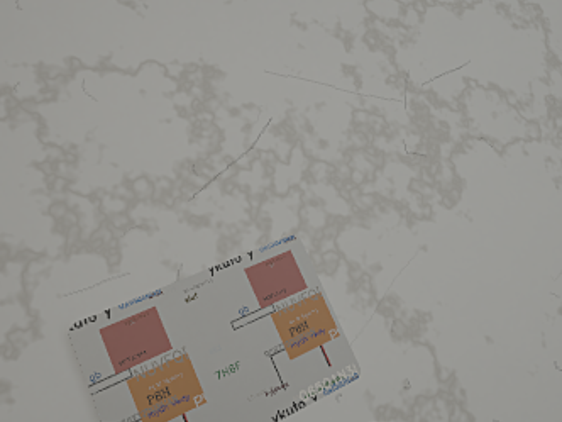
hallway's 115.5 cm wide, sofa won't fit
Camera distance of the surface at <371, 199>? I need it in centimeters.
It's roughly 21.3 cm from the lens.
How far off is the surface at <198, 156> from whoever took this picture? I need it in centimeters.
Looks like 19.1 cm.
